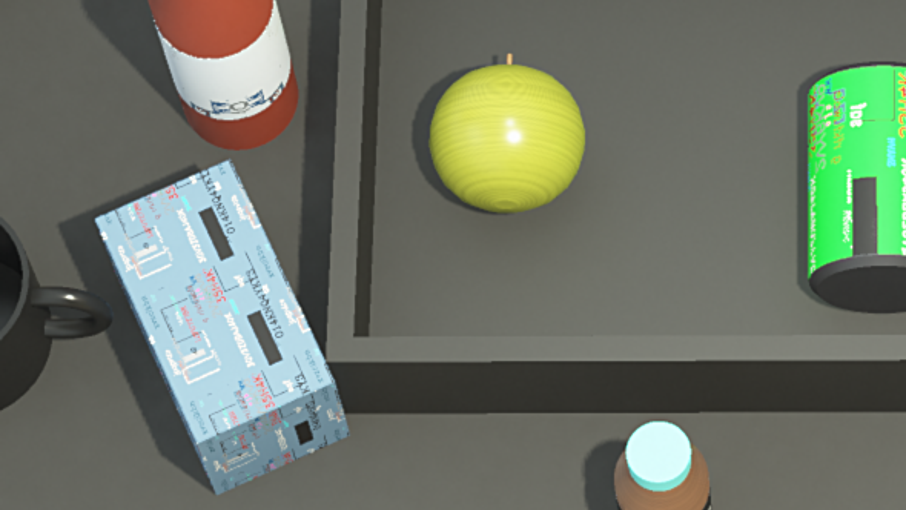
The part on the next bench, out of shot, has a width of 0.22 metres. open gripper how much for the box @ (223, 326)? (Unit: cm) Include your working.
Depth ~ 234.9 cm
Opposite edges: (155, 357), (292, 295)
Apparent span = sqrt((292 - 155)**2 + (357 - 295)**2) = 150 px
Focal length ~ 4800 px
Physical span = depth * apparent span / focal length = 234.9 * 150 / 4800 = 7.3 cm
